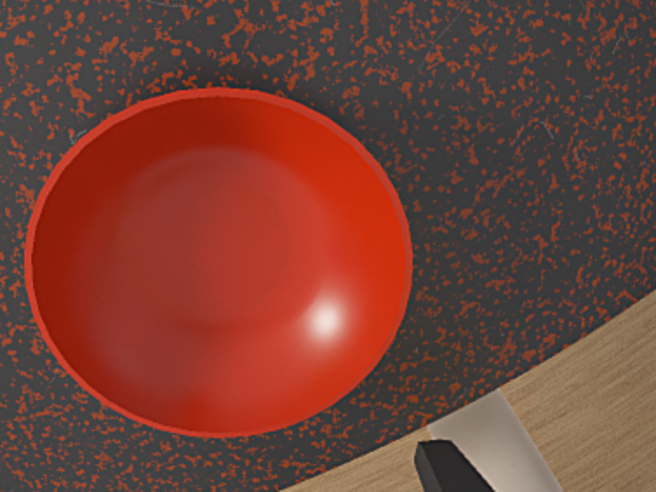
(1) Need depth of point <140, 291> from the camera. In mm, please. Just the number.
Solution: 251
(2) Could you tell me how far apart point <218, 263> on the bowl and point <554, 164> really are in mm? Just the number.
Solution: 168
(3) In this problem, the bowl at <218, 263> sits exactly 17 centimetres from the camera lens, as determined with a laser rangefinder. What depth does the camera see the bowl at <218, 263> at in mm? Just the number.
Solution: 170
